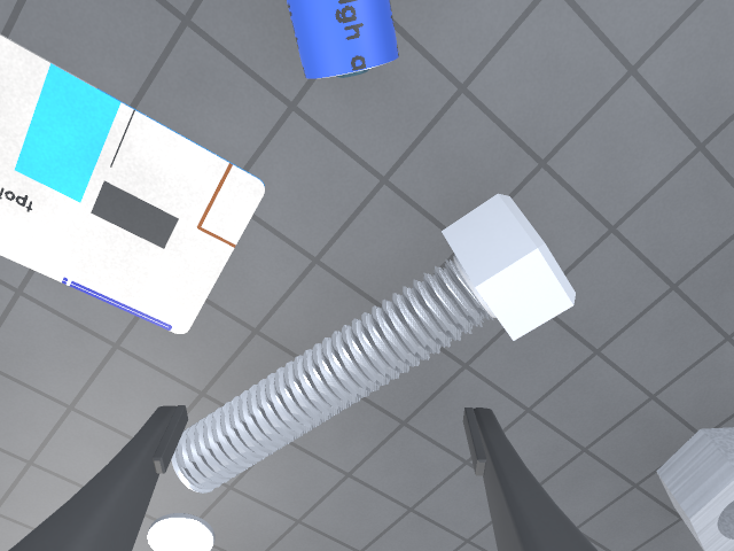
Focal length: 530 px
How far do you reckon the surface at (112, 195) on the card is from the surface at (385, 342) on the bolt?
0.08m
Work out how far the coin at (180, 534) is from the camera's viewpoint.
0.19m
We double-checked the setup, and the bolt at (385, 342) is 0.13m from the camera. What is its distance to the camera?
0.13m
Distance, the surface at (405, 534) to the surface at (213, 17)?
0.18m
